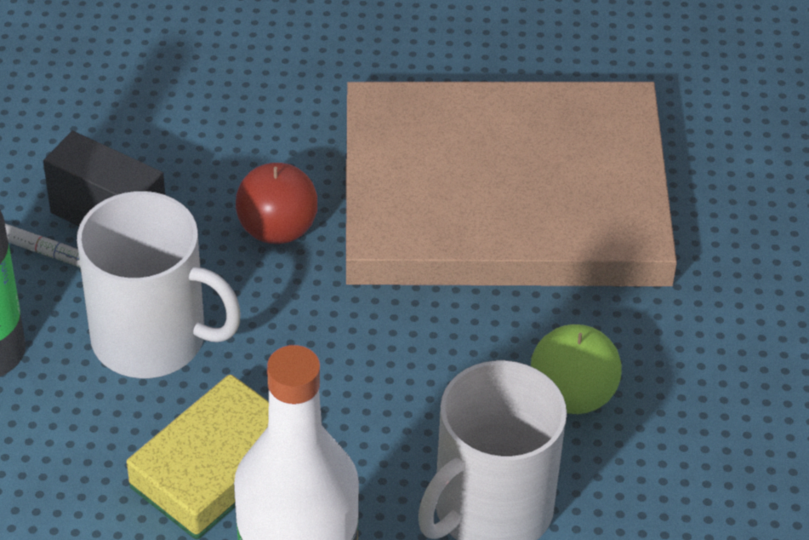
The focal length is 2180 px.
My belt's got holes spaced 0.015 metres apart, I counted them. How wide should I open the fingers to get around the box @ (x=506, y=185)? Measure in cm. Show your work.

Depth ≈ 170.6 cm
Opposite edges: (347, 183), (666, 183)
Span in pixels = 666 − 347 = 319 px
Real span = depth × span in pixels ÷ focal length = 170.6 × 319 ÷ 2180 = 25.0 cm
